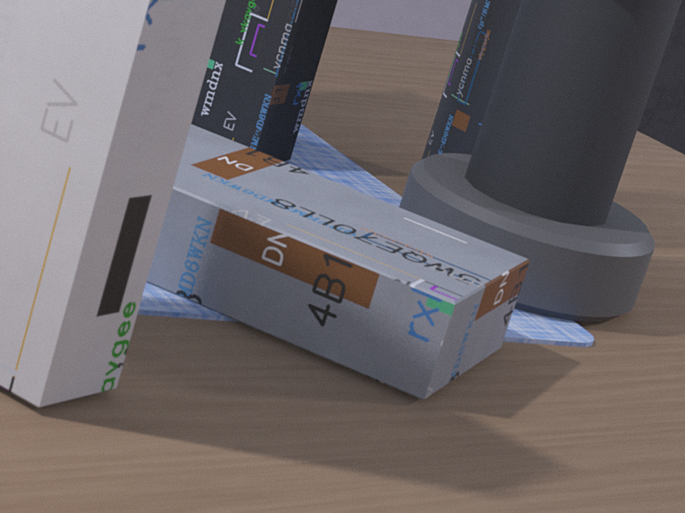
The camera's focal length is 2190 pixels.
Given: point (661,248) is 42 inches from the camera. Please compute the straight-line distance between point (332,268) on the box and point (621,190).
About 16.7 inches
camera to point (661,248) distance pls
42 inches
